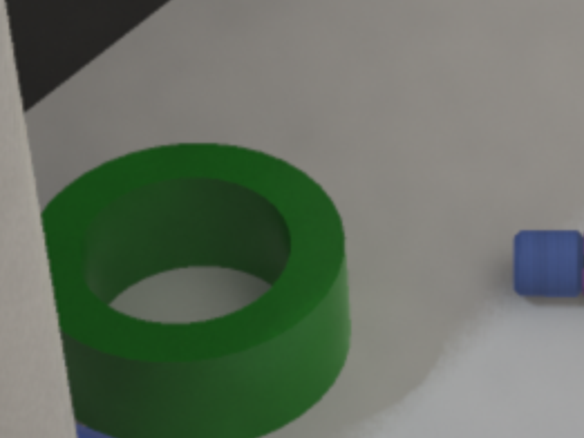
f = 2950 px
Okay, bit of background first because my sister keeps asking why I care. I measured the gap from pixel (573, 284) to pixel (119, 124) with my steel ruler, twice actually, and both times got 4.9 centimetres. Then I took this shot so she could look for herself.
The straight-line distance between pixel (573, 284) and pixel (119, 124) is 4.9 centimetres.
